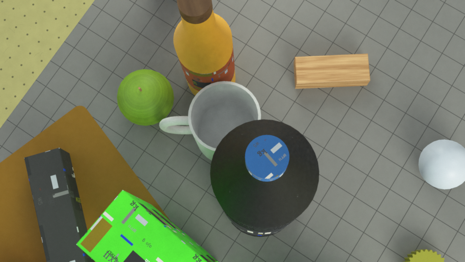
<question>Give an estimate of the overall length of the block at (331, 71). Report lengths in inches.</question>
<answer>3.5 inches</answer>
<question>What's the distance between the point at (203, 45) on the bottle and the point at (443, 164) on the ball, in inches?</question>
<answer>11.7 inches</answer>
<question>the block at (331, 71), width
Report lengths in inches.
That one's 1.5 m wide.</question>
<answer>Roughly 1.5 inches. The 1.5 m figure must have the wrong number or unit.</answer>
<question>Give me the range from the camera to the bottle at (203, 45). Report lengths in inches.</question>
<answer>22.4 inches</answer>
